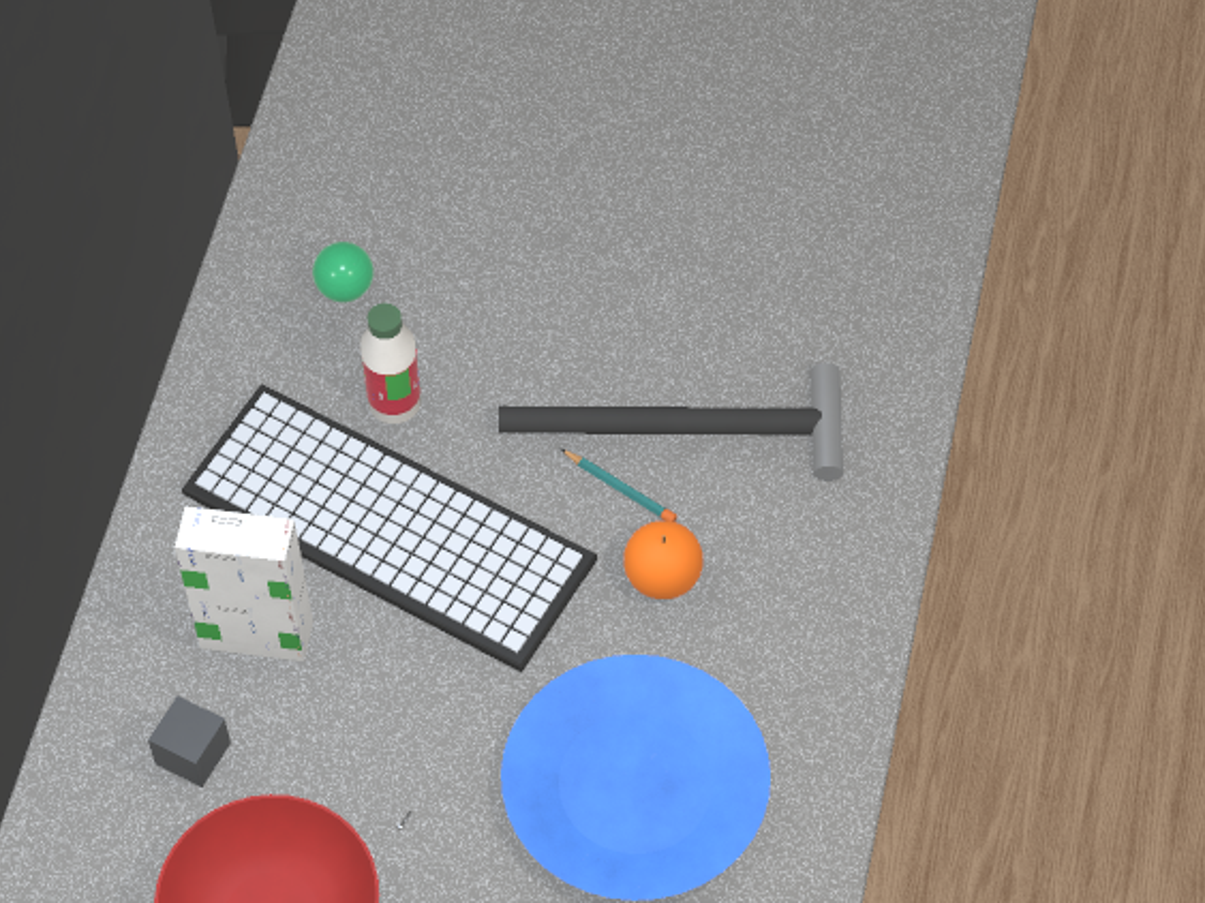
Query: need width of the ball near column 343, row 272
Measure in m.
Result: 0.06 metres.
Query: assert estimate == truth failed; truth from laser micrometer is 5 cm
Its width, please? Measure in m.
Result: 0.05 metres.
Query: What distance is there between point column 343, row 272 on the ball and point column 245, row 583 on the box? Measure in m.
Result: 0.35 metres.
